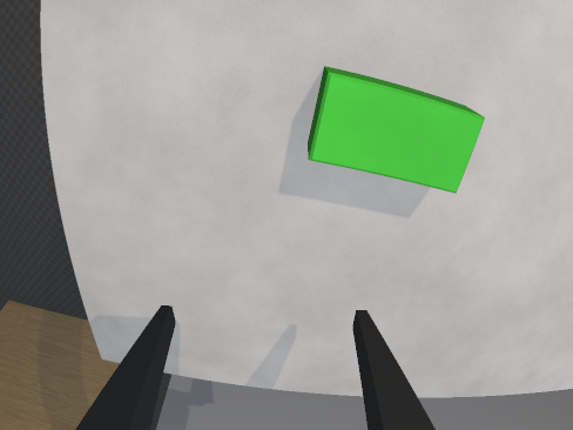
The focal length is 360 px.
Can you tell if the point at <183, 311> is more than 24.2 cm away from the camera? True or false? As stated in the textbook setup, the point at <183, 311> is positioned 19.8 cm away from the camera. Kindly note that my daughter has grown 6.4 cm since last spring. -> False.
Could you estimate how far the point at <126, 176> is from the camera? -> Approximately 15.6 cm.
